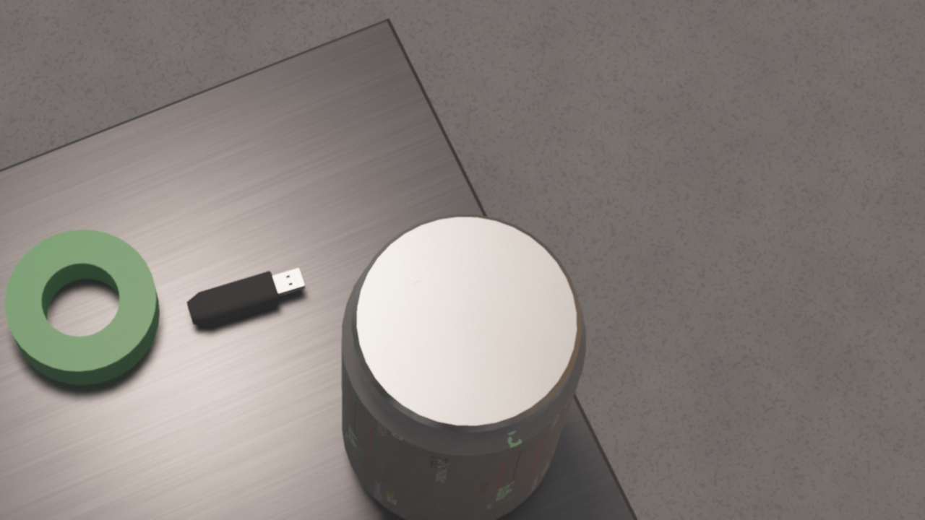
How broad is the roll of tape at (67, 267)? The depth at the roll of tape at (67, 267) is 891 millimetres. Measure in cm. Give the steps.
Distance ≈ 89.1 cm (as stated)
Endpoints: (9, 327), (154, 287)
Size in pixels = √((154 - 9)² + (327 - 287)²) = 150 px
Focal length ≈ 2170 px
Physical size = distance · size in pixels / focal length = 89.1 · 150 / 2170 = 6.2 cm
